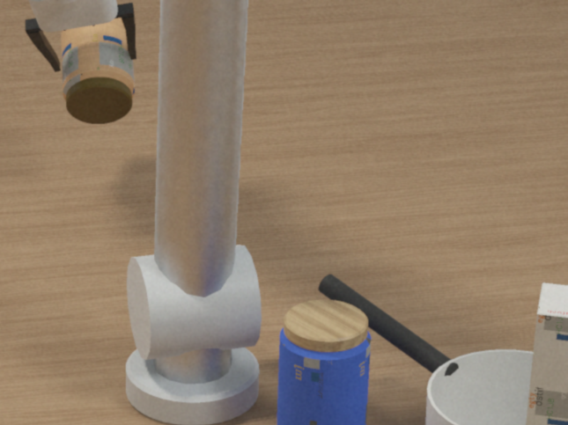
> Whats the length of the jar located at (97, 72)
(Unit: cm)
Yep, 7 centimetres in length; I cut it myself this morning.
7
